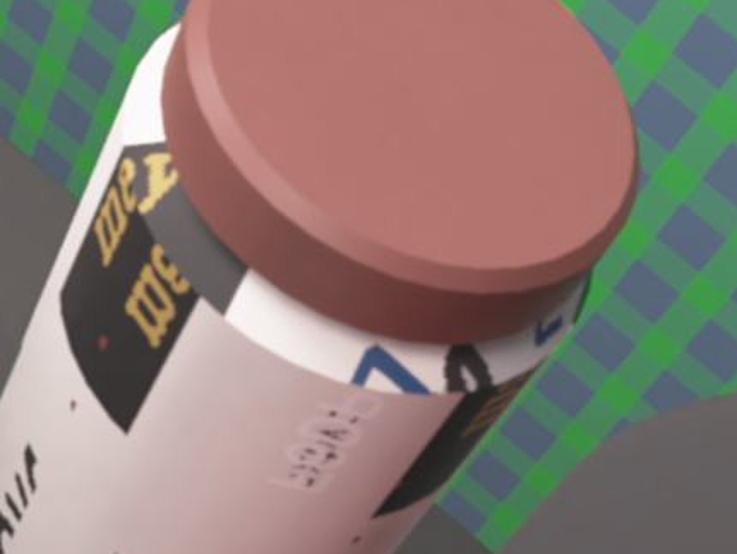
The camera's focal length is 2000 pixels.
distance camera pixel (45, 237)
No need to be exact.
~0.4 metres
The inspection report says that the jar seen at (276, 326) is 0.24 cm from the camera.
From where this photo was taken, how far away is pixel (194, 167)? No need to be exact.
~0.23 metres
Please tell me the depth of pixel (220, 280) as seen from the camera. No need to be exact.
~0.24 metres
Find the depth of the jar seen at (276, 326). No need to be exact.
I think there's been a mix-up: it looks like 0.24 metres, not 0.24 cm.
